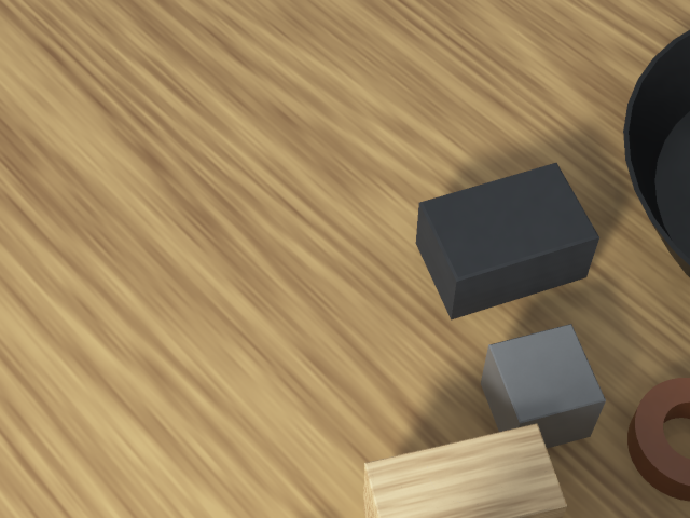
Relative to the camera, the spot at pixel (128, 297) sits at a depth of 62cm.
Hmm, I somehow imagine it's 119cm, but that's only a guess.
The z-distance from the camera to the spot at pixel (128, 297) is 62cm.
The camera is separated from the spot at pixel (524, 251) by 59cm.
